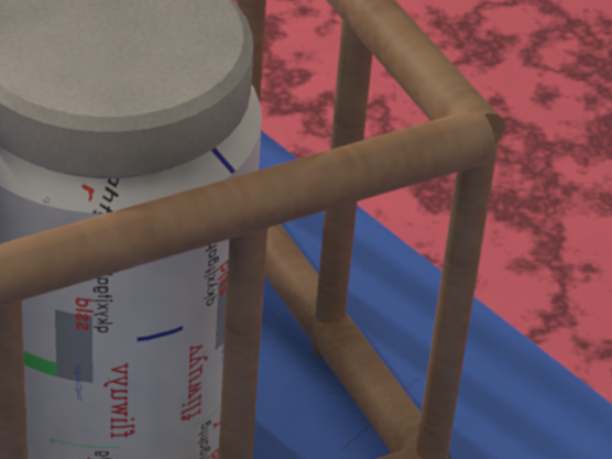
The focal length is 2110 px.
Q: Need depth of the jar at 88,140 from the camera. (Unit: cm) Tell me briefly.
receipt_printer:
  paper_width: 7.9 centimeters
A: That's 39.3 cm.
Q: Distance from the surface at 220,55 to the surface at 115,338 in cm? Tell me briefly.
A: Estimated: 6.2 cm.
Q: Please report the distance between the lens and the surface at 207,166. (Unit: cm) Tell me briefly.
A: Somewhere near 41 cm.
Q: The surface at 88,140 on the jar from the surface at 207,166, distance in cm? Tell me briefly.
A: Close to 2.7 cm.
